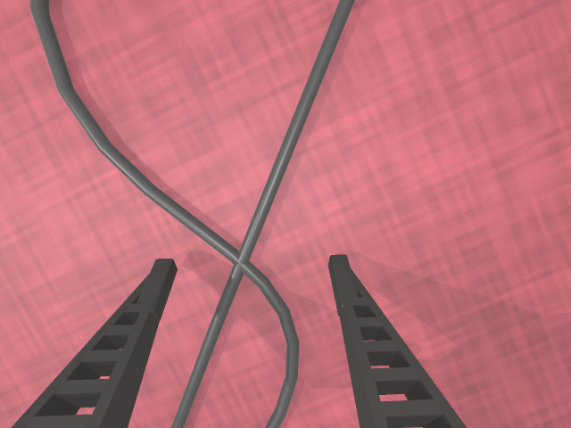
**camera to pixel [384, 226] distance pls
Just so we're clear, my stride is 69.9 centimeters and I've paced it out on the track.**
10.9 centimeters

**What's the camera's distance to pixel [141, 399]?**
12.1 centimeters

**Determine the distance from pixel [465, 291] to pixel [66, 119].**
18.6 centimeters

